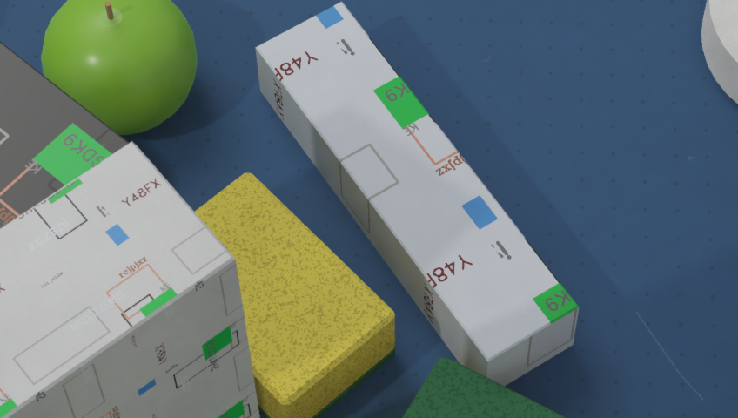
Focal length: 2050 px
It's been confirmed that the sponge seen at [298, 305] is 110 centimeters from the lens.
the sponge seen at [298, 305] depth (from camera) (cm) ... 110
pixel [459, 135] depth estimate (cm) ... 121
